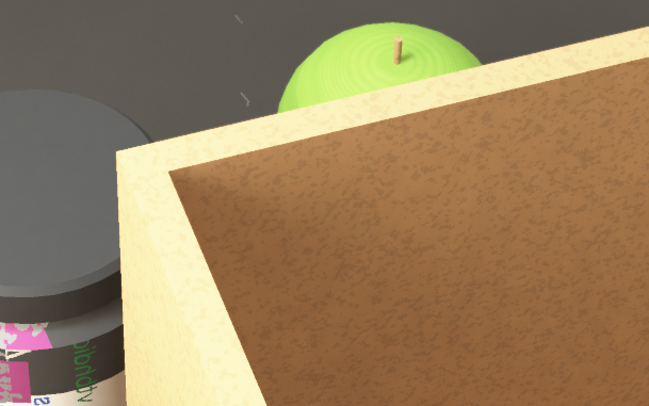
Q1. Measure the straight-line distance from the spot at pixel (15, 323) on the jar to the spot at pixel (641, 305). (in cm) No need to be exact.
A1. 16

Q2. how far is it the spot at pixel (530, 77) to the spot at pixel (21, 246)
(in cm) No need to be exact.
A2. 16

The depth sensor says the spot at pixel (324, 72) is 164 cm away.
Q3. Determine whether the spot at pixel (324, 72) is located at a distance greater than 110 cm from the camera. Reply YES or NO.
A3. YES

